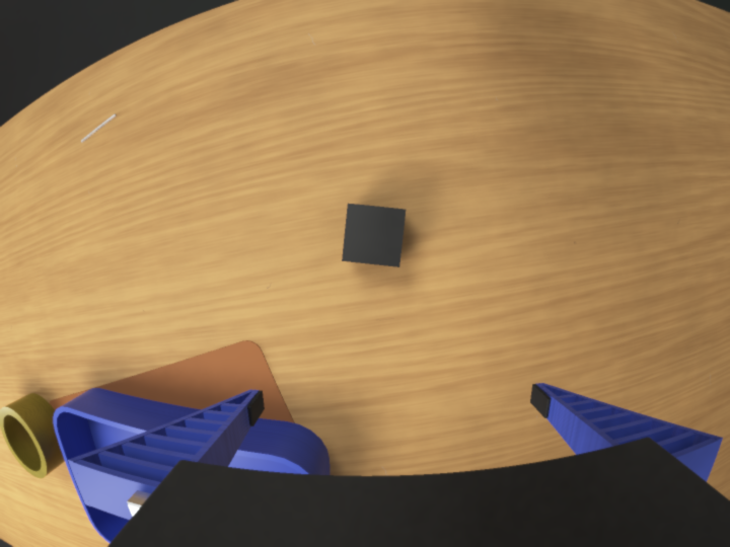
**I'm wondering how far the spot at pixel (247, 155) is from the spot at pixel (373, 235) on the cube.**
About 0.12 m.

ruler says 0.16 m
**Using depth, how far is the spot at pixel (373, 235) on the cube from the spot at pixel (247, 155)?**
I get 0.16 m.

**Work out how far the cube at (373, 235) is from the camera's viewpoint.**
The camera is 0.301 m from the cube at (373, 235).

